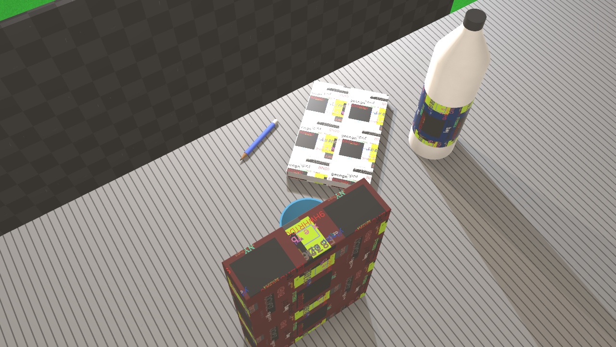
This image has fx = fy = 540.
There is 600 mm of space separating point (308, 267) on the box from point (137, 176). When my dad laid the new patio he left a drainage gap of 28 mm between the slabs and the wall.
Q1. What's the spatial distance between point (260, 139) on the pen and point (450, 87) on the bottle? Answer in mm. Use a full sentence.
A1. In the real scene, point (260, 139) on the pen and point (450, 87) on the bottle are separated by 438 mm, point to point.

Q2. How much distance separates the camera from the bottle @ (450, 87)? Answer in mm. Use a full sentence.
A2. Seen from the camera, the bottle @ (450, 87) lies at a depth of 1016 mm.

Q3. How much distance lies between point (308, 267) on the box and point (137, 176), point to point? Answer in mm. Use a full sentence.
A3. The vector from point (308, 267) on the box to point (137, 176) has a length of 600 mm.

